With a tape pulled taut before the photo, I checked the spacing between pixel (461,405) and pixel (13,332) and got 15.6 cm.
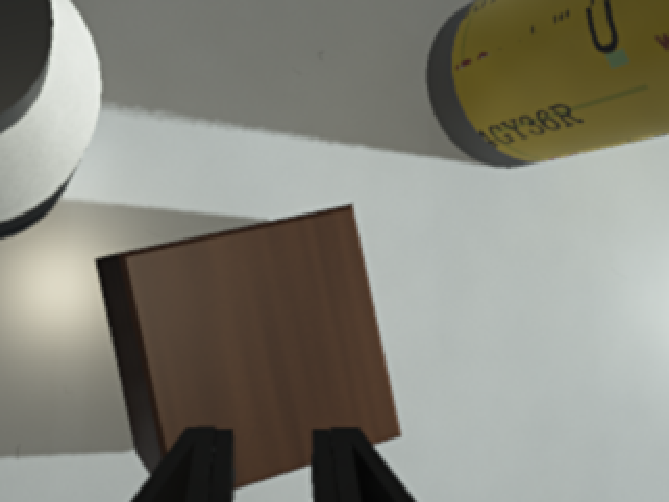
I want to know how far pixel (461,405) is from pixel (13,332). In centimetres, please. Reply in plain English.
The Euclidean distance from pixel (461,405) to pixel (13,332) measures 15.6 cm.
